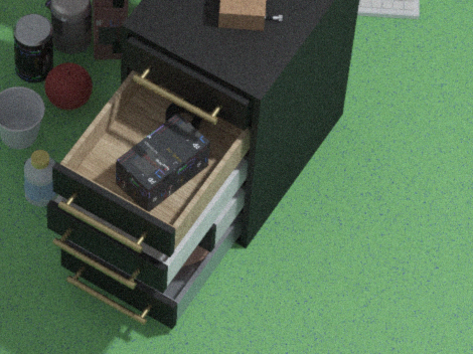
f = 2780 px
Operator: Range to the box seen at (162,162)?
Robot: 425 cm
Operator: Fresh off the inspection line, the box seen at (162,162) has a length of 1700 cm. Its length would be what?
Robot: Roughly 15 cm. The 1700 cm figure must have the wrong number or unit.
